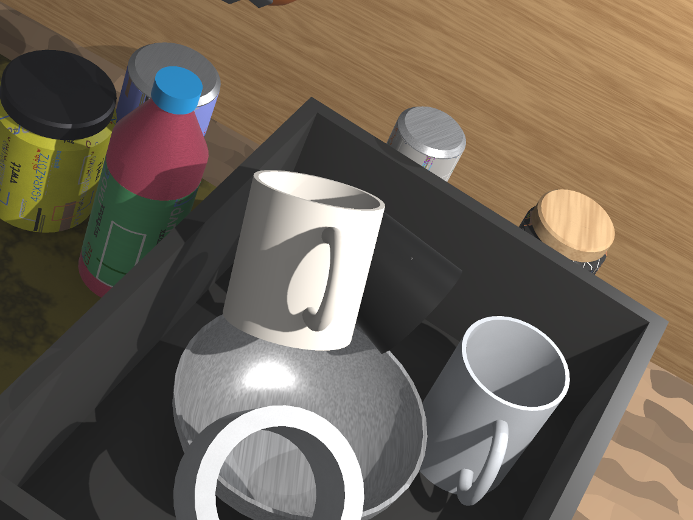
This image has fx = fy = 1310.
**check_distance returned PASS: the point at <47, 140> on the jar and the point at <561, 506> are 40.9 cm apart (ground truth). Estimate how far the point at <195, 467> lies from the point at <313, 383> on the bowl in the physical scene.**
Straight line: 19.8 cm.

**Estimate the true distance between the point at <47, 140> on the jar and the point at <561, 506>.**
40.9 cm

